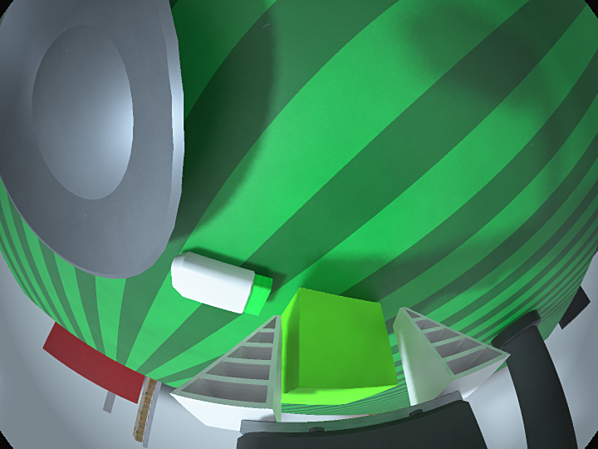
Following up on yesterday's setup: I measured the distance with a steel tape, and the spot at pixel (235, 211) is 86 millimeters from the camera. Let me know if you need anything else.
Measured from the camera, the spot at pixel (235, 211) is 86 millimeters away.
